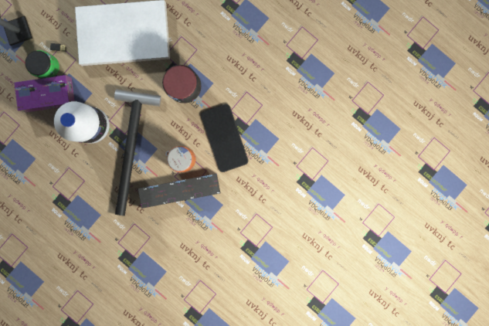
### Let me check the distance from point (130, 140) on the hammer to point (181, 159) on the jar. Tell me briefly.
Between point (130, 140) on the hammer and point (181, 159) on the jar, the distance is 0.16 meters.

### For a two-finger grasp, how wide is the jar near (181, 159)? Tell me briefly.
Width-wise, the jar near (181, 159) comes in at 0.06 meters.

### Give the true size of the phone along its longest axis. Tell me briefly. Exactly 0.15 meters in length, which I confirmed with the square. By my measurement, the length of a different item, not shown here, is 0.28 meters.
The true length of the phone, not its pixel size, is 0.15 meters.

